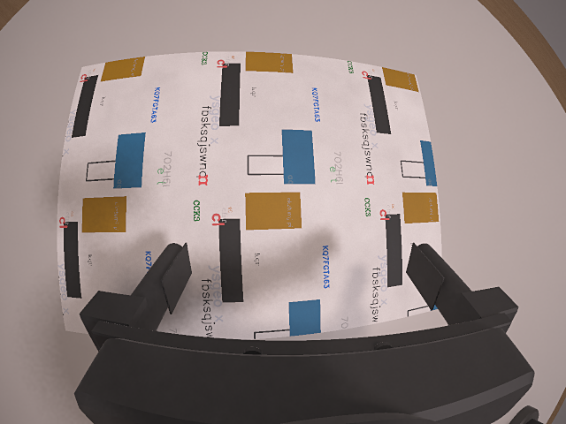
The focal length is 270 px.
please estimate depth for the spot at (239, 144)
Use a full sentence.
Relative to the camera, the spot at (239, 144) sits at a depth of 7 inches.
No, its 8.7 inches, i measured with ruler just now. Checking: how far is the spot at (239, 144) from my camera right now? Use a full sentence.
The range from the camera to the spot at (239, 144) is 8.7 inches.
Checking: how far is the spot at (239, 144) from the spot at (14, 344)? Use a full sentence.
A string stretched from the spot at (239, 144) to the spot at (14, 344) would measure 12.6 inches.
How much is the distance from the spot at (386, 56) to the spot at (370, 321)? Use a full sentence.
The vector from the spot at (386, 56) to the spot at (370, 321) has a length of 11.1 inches.
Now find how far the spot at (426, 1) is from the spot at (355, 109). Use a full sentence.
Between the spot at (355, 109) and the spot at (426, 1), the distance is 11.2 inches.
